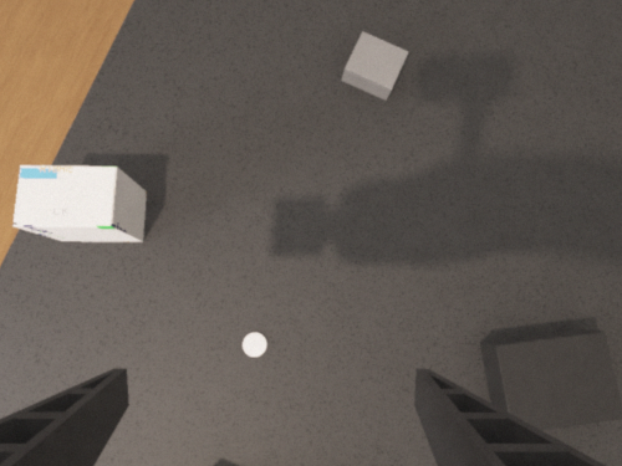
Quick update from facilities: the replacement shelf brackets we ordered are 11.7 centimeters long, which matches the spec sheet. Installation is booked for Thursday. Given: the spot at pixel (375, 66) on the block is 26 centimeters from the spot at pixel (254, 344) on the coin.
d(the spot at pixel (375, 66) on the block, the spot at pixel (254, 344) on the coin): 26 centimeters
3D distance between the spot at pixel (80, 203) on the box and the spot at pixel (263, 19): 23.9 centimeters
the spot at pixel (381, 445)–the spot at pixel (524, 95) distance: 33.9 centimeters
